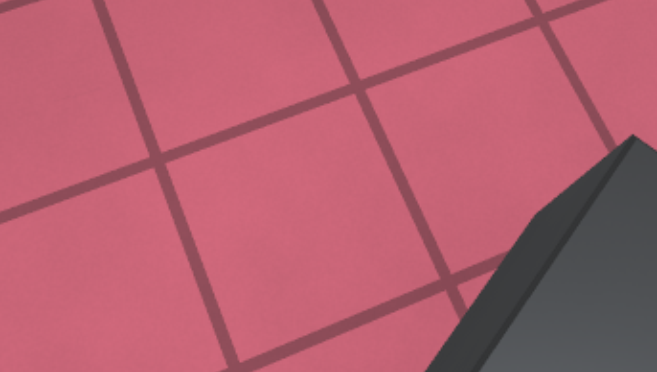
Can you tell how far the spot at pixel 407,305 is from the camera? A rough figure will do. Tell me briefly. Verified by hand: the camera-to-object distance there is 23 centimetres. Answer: 23 centimetres.
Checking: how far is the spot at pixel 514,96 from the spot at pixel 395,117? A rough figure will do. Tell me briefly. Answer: Straight line: 3 centimetres.
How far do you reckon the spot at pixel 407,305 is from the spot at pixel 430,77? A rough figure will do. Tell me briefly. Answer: Straight line: 6 centimetres.
